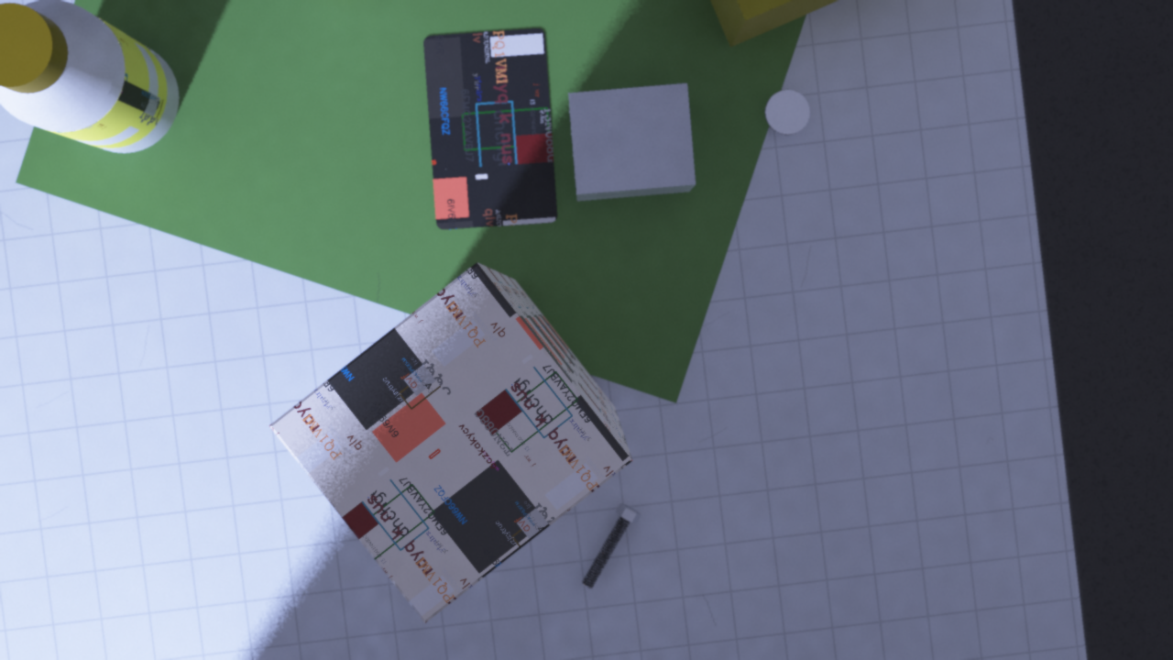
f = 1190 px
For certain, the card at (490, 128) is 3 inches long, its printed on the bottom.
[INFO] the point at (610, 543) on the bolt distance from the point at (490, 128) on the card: 7 inches
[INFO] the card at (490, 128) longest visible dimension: 3 inches
